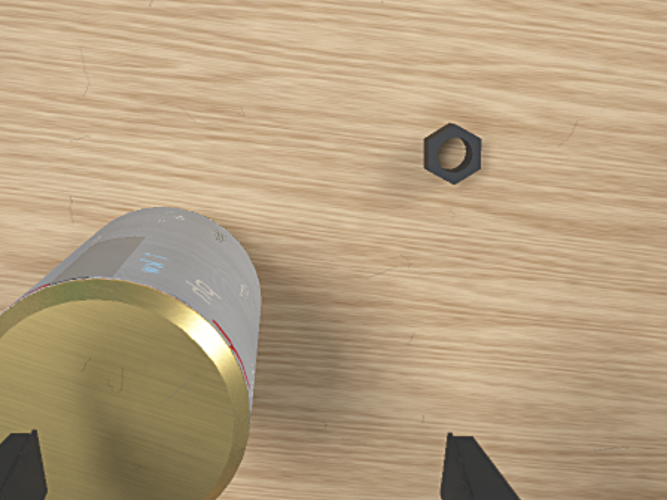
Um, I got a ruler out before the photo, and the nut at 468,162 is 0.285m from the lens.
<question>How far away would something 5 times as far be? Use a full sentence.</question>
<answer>Going by the figure you gave, it's 1.425m.</answer>
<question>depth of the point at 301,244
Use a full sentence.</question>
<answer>Relative to the camera, the point at 301,244 sits at a depth of 0.297m.</answer>
